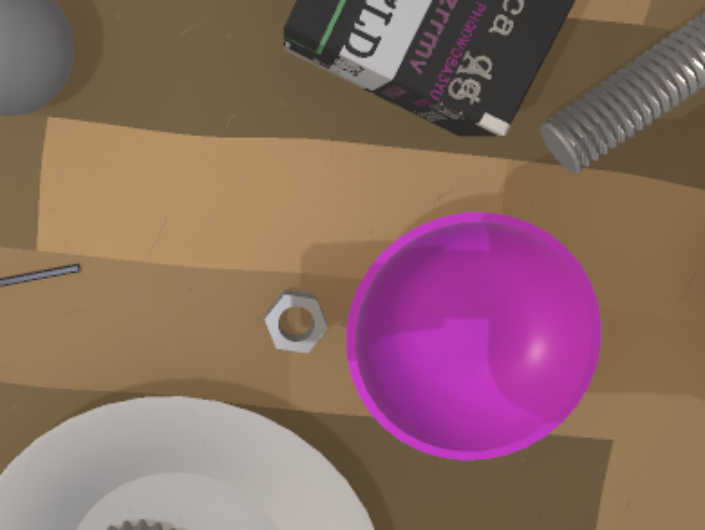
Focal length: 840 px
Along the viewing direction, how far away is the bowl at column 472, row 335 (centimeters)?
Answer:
30 cm
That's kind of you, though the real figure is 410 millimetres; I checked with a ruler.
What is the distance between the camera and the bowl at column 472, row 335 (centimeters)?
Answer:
41 cm
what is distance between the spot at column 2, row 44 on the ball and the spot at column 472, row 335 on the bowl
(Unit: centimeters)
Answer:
24.7 cm
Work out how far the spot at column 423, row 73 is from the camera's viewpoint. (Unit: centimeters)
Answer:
31.3 cm
